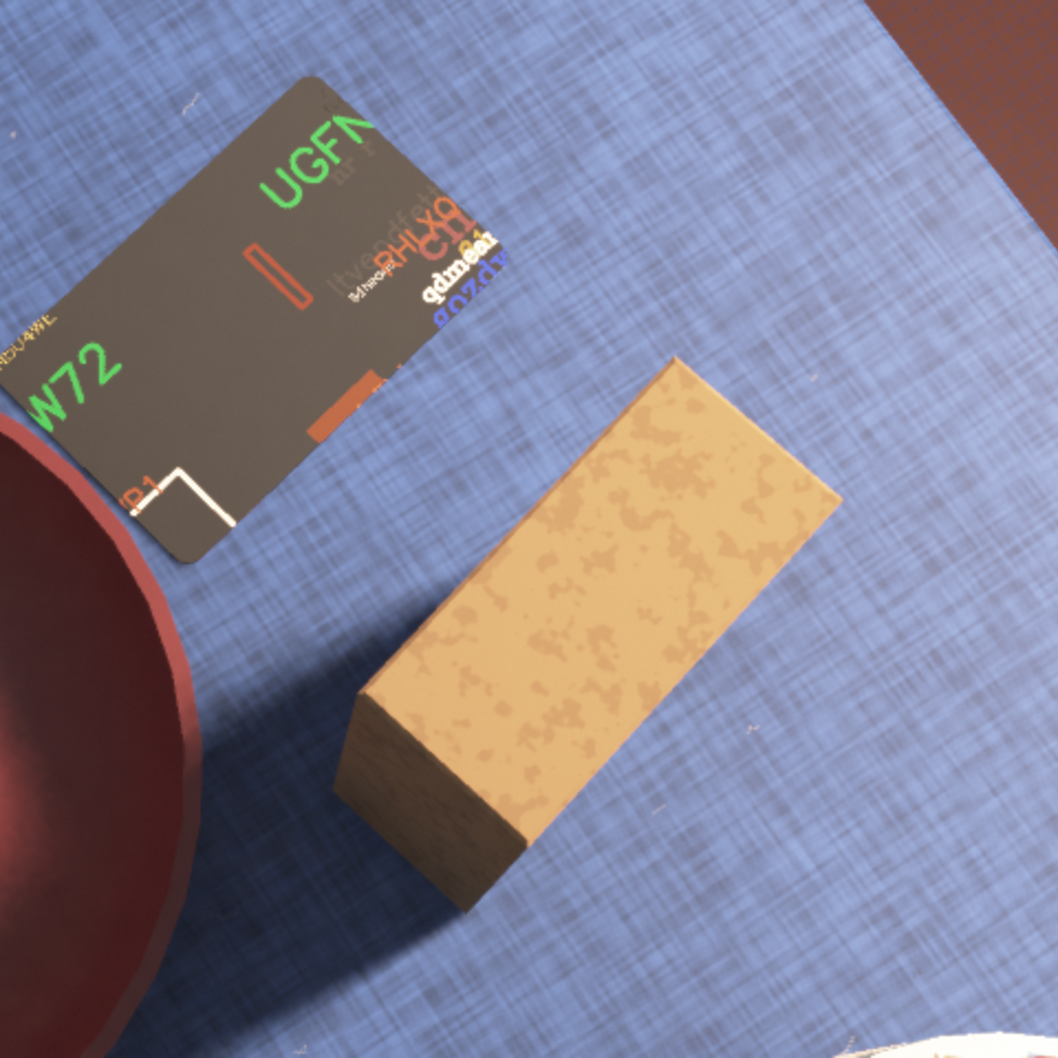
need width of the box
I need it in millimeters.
32 mm
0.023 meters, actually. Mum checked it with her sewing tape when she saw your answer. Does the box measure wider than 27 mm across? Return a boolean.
False
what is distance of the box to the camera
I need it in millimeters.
255 mm
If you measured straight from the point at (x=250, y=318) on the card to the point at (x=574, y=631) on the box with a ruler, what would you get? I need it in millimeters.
95 mm
